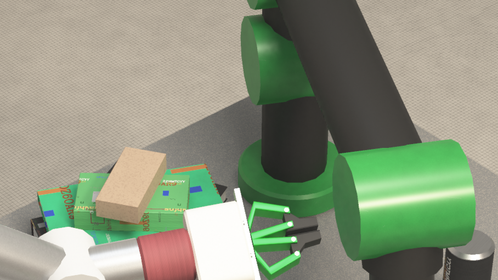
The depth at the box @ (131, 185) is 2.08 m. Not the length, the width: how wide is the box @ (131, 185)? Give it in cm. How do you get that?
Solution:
Distance ≈ 208.0 cm (given)
Edge pixels: (110, 174), (152, 196)
Size in pixels = sqrt((152 - 110)^2 + (196 - 174)^2) = 47 px
Focal length ≈ 1790 px
Real size = distance * size in pixels / focal length = 208.0 * 47 / 1790 = 5.5 cm
